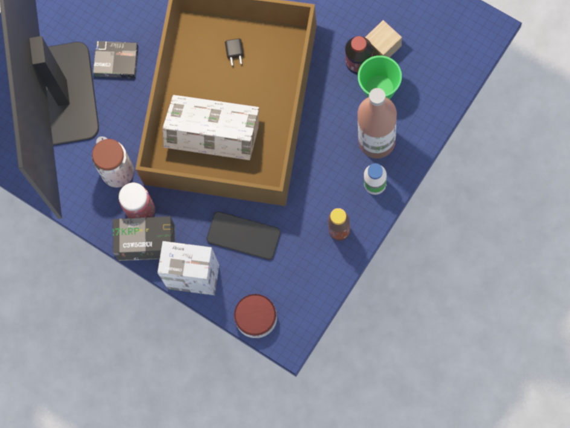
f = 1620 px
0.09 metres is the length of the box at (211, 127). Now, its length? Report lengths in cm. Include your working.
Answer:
Actual size ≈ 9.0 cm (given)
So the length is 9.0 cm.
